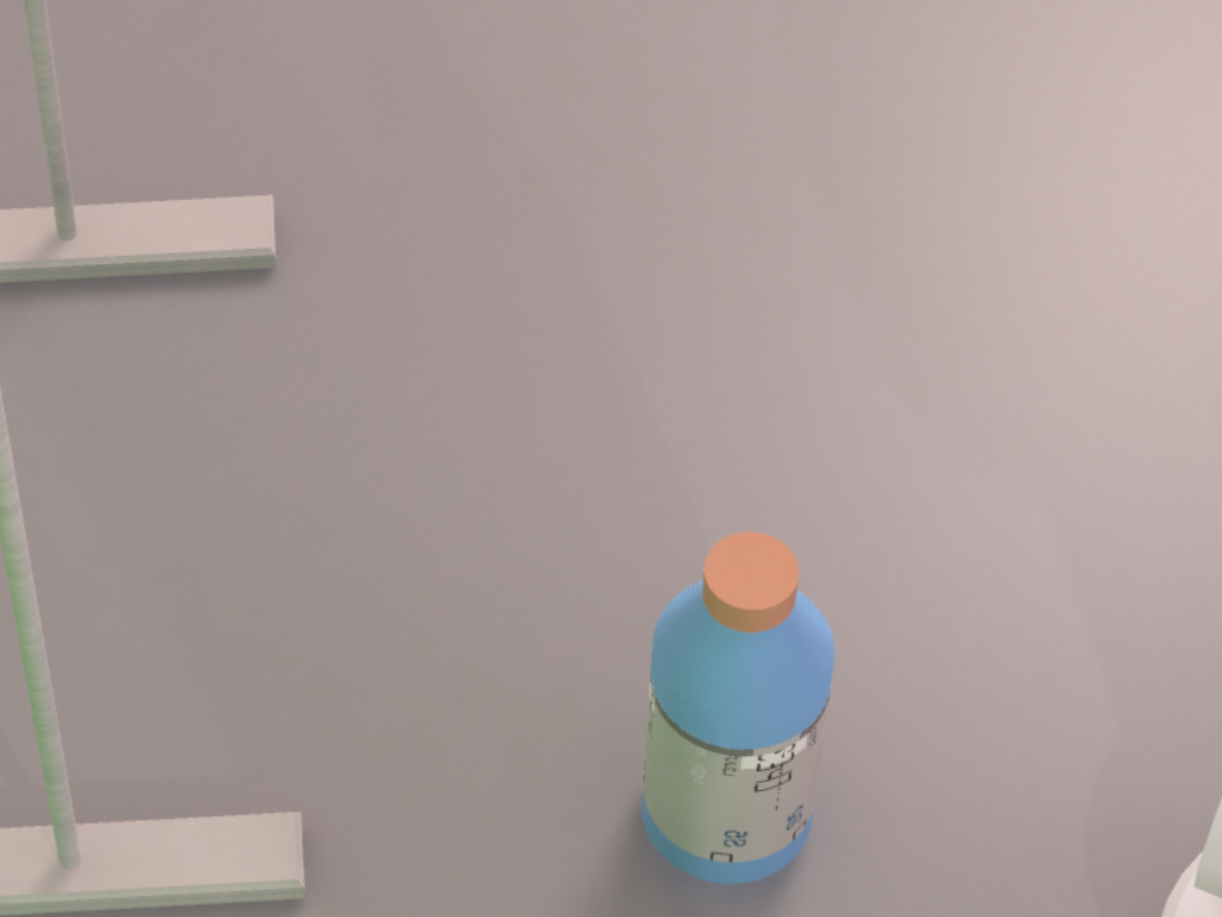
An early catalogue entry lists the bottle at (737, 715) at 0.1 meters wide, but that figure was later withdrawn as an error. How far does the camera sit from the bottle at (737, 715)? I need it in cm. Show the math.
Physical span ~ 5.8 cm
Edge pixels: (648, 696), (825, 718)
Span in pixels = sqrt((825 - 648)**2 + (718 - 696)**2) = 178 px
Focal length ~ 3790 px
Distance from the camera = focal length * physical span / span in pixels = 3790 * 5.8 / 178 = 123.5 cm
